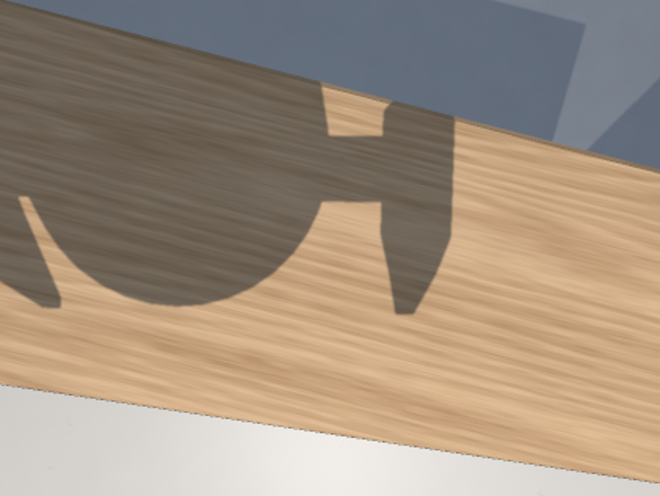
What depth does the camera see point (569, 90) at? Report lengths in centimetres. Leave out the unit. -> 114.3
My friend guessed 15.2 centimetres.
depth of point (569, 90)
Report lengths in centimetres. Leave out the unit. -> 114.3
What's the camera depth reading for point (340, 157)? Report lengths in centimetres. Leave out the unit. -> 22.7
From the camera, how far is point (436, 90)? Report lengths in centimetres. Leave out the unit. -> 112.4
